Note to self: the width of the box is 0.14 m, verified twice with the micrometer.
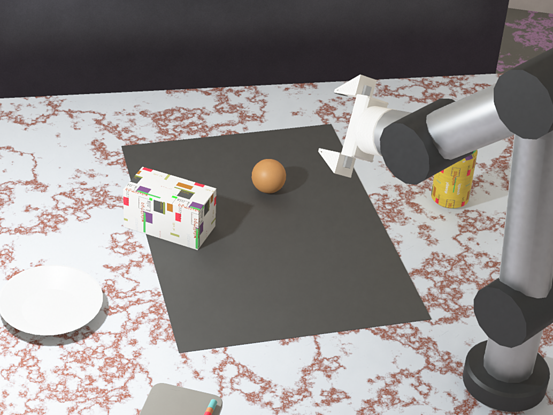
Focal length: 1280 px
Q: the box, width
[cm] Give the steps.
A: Actual span = 14.0 cm, as given
So the width is 14.0 cm.
